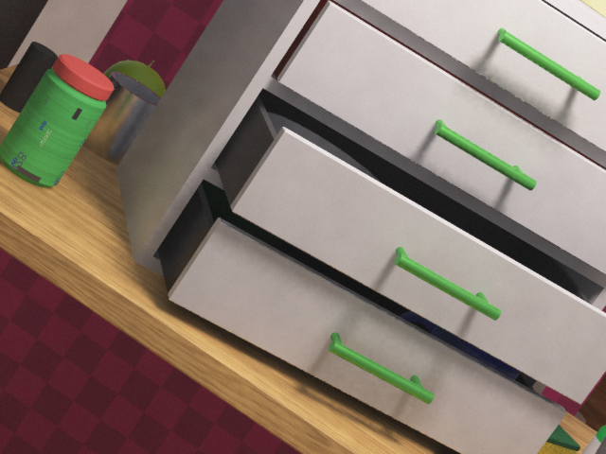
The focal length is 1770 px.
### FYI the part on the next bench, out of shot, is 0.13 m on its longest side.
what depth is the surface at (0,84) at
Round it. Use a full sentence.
Seen from the camera, the surface at (0,84) lies at a depth of 1.9 m.

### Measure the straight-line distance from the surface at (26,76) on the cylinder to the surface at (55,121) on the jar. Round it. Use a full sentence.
The straight-line distance between the surface at (26,76) on the cylinder and the surface at (55,121) on the jar is 0.2 m.

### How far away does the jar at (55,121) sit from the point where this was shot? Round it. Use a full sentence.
Along the camera's viewing axis, the jar at (55,121) is 1.6 m out.

